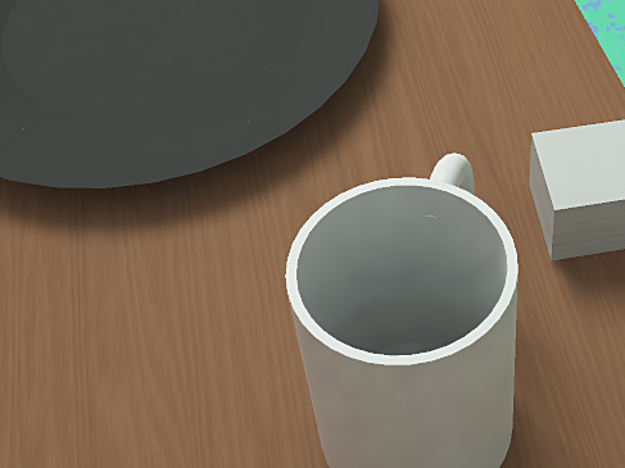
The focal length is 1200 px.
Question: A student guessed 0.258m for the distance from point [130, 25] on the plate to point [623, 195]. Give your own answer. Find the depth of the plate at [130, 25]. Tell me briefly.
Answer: Roughly 0.562m.

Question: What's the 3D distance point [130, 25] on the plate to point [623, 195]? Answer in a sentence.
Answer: It's about 0.247m.

